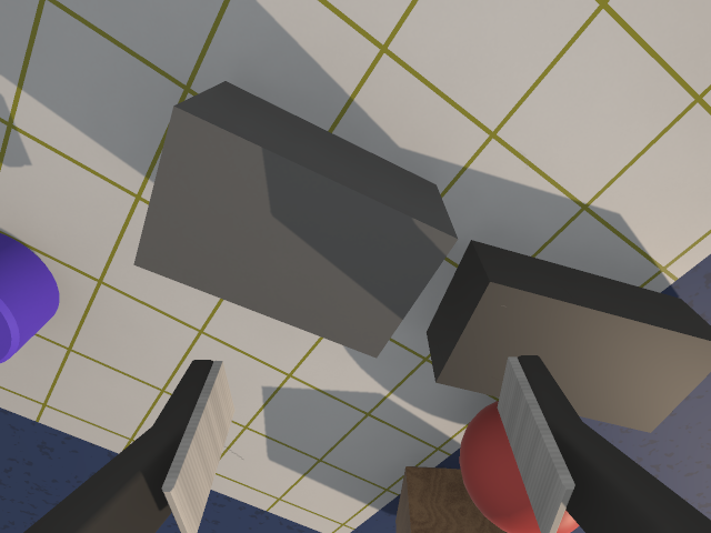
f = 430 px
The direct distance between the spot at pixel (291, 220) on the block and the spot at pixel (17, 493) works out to 0.214 m.
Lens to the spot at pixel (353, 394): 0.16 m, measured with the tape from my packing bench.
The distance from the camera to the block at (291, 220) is 0.088 m.
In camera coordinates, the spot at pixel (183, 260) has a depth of 0.094 m.
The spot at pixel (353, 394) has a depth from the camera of 0.16 m.
